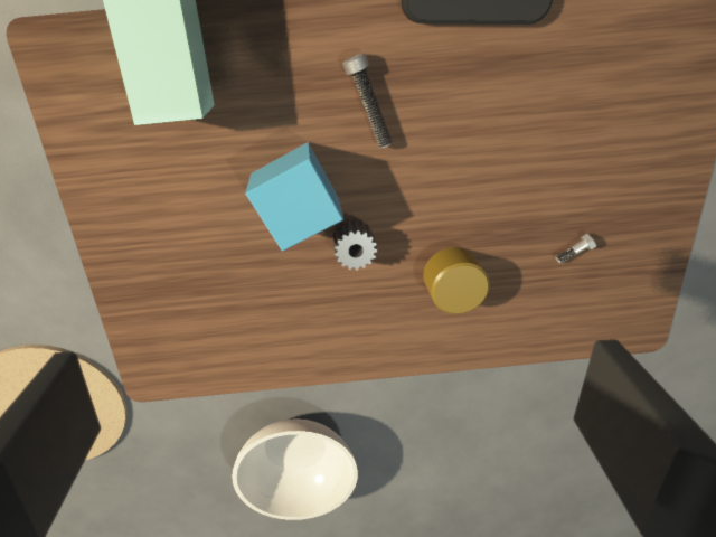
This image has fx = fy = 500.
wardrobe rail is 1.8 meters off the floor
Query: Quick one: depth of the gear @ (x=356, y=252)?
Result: Approx. 0.298 meters.
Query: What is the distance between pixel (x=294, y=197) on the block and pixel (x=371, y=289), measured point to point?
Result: Approx. 0.096 meters.
